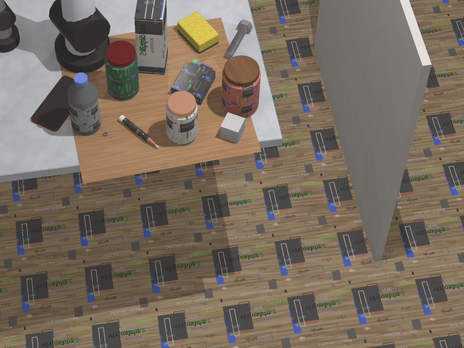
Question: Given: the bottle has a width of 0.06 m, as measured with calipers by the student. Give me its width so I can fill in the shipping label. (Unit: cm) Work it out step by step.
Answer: True size = 6.0 cm, as given
No estimate is needed, so the answer is 6.0 cm.
